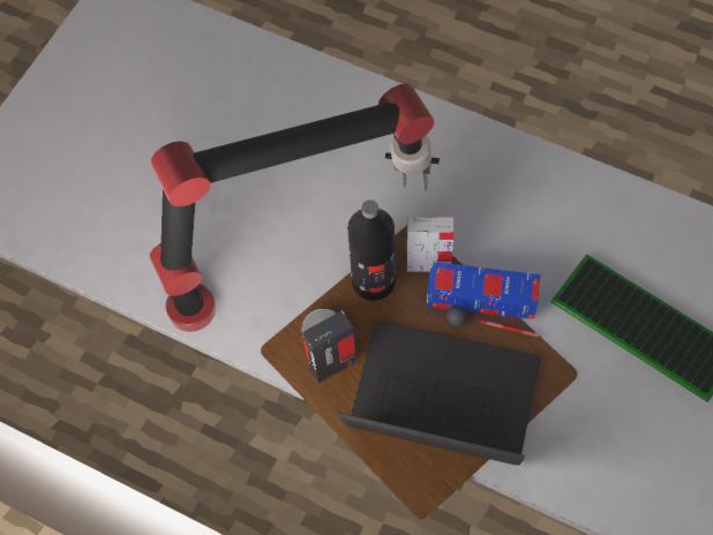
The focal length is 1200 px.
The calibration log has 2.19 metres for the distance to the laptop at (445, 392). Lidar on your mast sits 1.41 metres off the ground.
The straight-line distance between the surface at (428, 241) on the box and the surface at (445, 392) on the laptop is 0.28 metres.
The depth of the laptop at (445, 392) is 2.19 metres.
